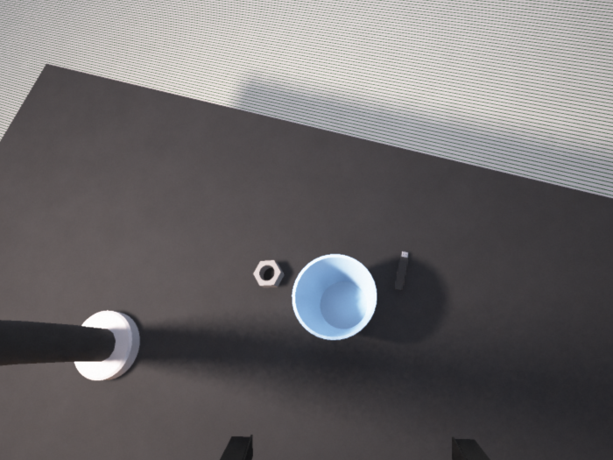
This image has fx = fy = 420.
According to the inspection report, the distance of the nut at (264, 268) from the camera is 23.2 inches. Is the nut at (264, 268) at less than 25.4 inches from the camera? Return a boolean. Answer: True
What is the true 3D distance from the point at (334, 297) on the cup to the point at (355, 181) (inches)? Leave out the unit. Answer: 6.7
